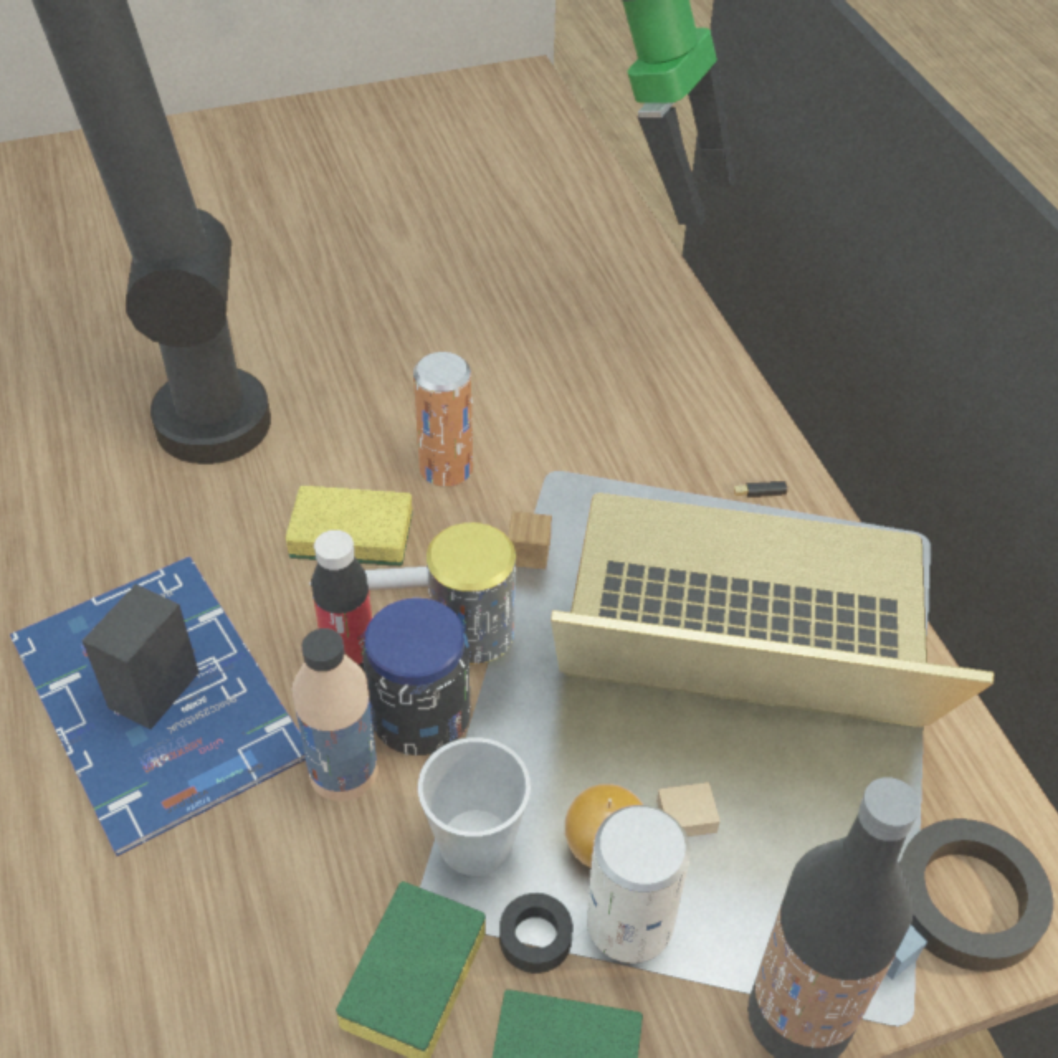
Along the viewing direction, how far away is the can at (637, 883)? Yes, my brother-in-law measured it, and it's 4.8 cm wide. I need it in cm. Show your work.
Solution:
True size ~ 4.8 cm (given)
Edge pixels: (590, 876), (681, 891)
Size in pixels = sqrt((681 - 590)**2 + (891 - 876)**2) = 92 px
Focal length ~ 1330 px
Depth = focal length * true size / size in pixels = 1330 * 4.8 / 92 = 69.4 cm
